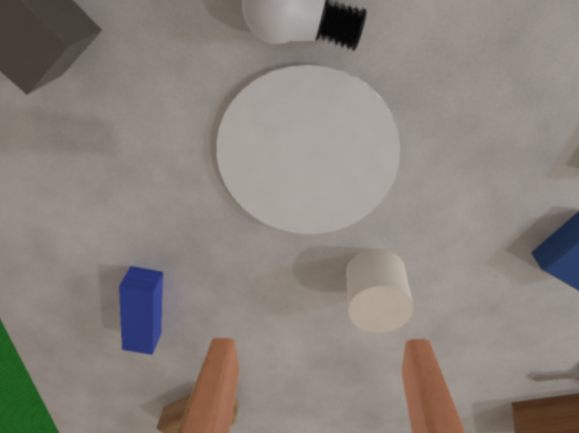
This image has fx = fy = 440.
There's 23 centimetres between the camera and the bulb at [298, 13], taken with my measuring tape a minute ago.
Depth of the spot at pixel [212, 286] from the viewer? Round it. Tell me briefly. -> The depth is 38 centimetres.
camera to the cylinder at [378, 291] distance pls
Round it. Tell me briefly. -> That's 31 centimetres.
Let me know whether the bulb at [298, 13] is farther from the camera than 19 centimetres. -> Yes.
